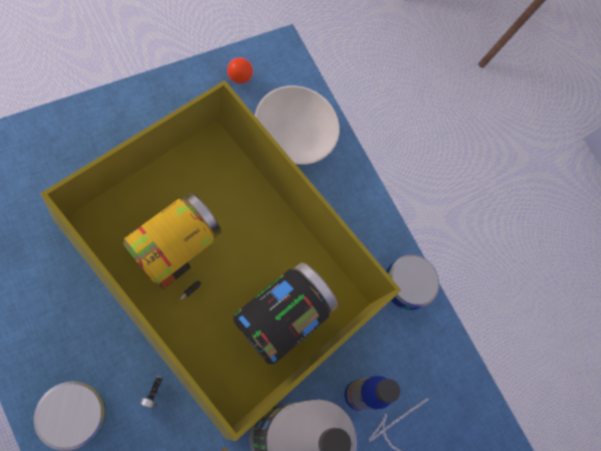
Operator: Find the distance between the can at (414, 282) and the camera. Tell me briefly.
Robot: 0.98 m from the camera.
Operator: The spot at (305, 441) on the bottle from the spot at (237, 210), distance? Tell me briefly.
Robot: Close to 0.43 m.
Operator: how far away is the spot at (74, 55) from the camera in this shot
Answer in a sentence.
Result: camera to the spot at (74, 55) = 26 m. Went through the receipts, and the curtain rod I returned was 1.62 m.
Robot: That 26 m doesn't fit this picture. I'd estimate 1.94 m.
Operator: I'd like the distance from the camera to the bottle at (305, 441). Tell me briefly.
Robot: Around 0.65 m.
